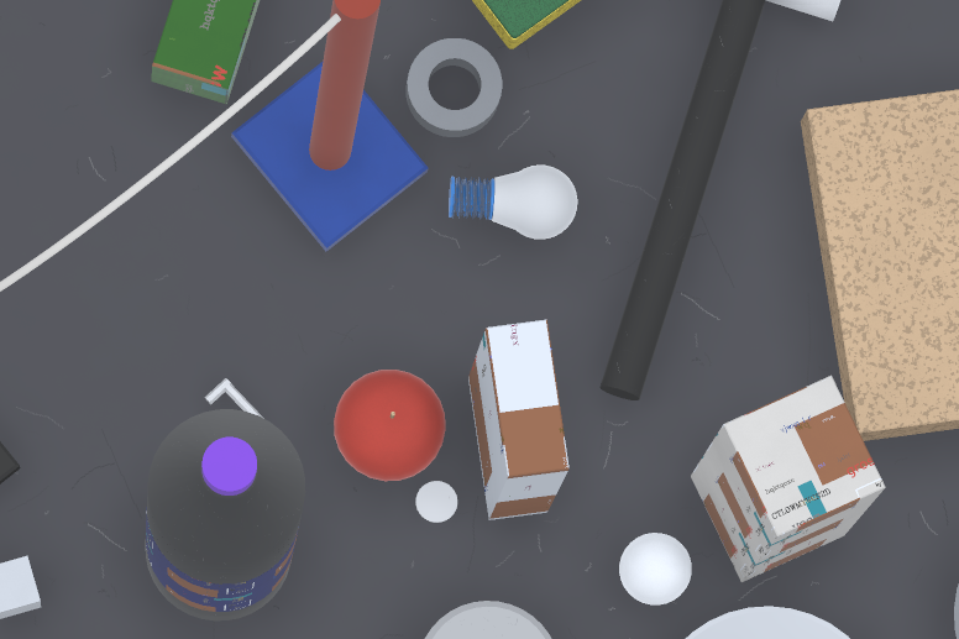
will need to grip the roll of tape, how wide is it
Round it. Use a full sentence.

In reality, the roll of tape is 6 cm wide.

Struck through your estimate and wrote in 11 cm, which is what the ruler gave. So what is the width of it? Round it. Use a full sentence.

Width-wise, the roll of tape comes in at 11 cm.

